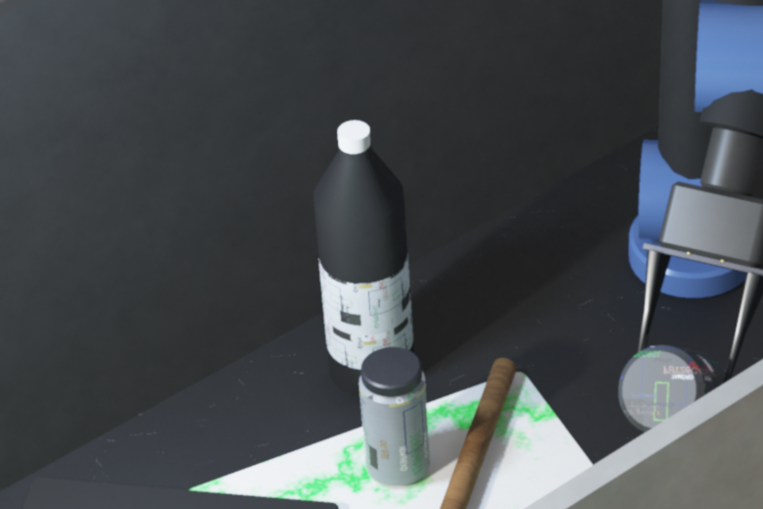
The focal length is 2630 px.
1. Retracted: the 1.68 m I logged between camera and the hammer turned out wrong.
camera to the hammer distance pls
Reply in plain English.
The z-distance from the camera to the hammer is 2.56 m.
